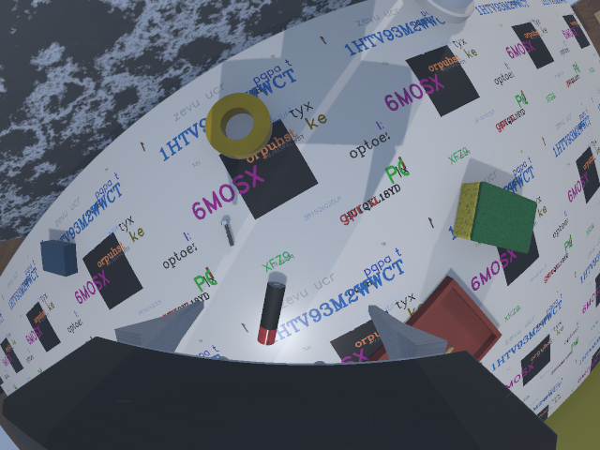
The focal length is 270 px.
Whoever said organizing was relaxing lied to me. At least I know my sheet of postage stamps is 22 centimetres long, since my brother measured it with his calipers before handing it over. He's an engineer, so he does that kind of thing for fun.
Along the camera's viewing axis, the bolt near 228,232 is 26 centimetres out.
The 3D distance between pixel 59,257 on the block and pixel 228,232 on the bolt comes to 23 centimetres.
